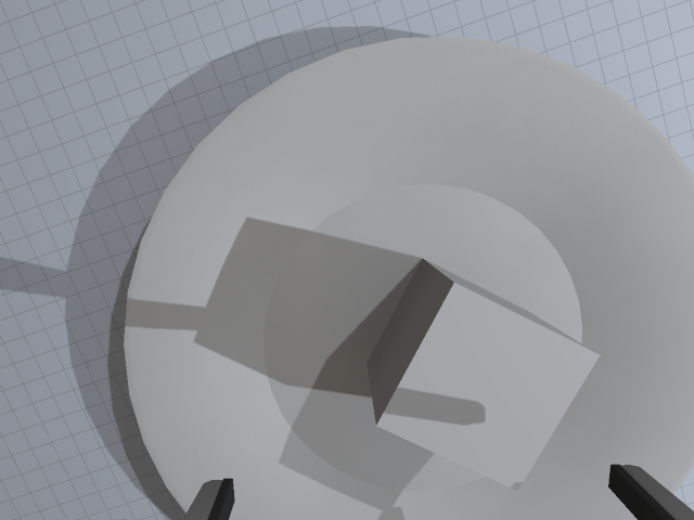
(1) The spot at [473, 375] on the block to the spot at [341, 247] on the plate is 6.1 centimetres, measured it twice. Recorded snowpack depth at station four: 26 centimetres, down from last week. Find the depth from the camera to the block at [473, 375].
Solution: 10.8 centimetres.
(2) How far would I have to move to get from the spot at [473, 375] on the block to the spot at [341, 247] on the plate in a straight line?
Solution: 6.1 centimetres.
